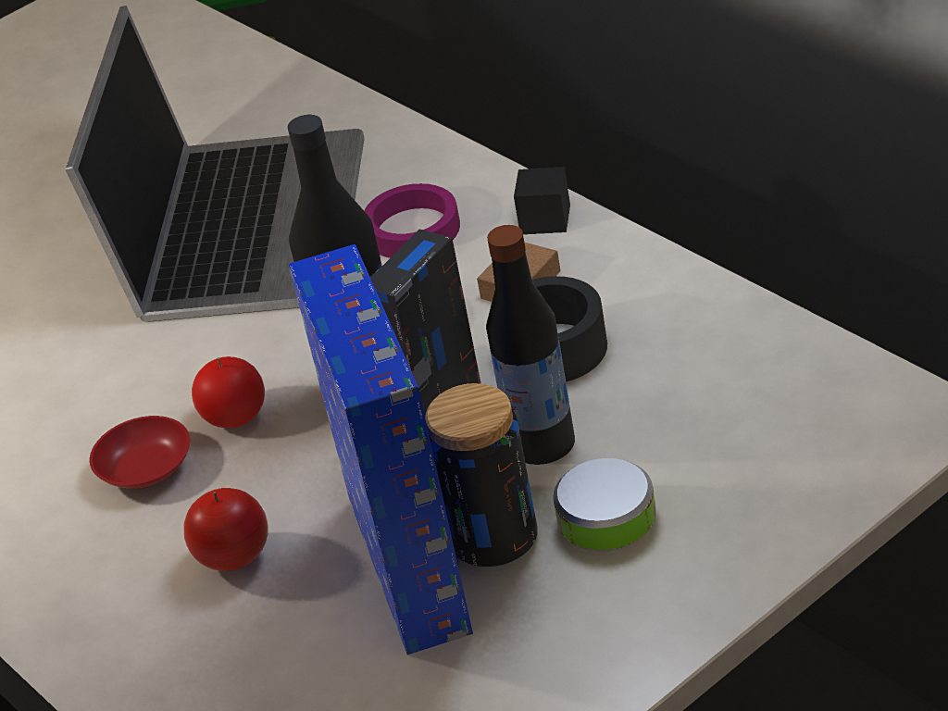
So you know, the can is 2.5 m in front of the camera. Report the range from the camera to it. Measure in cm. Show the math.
Depth = 250.0 cm (from the question)
Answer: 250.0 cm
